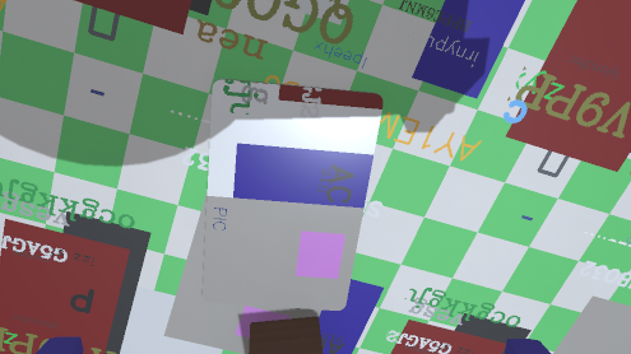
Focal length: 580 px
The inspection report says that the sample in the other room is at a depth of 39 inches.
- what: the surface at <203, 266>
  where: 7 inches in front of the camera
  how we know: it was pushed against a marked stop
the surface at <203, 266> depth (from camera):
7 inches
